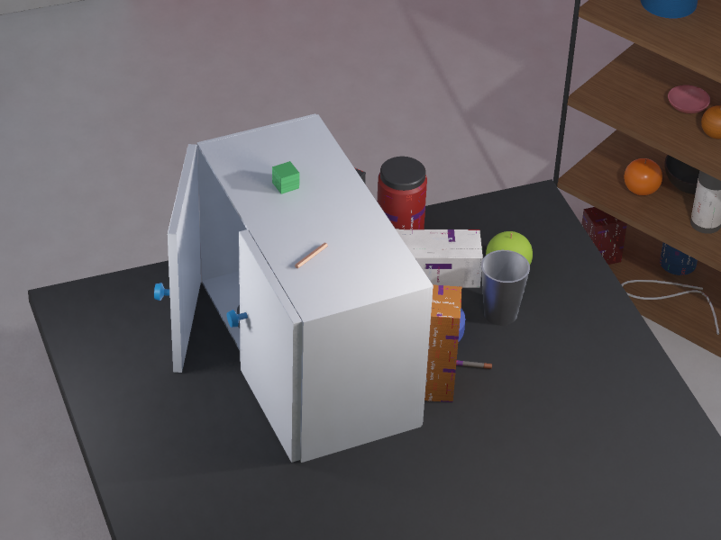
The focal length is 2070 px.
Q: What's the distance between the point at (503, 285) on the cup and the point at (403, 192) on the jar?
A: 0.26m
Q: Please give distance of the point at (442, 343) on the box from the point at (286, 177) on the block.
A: 0.35m
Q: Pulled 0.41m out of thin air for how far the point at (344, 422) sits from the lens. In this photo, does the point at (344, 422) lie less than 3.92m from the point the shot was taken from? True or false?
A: true
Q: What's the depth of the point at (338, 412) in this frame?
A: 3.13m
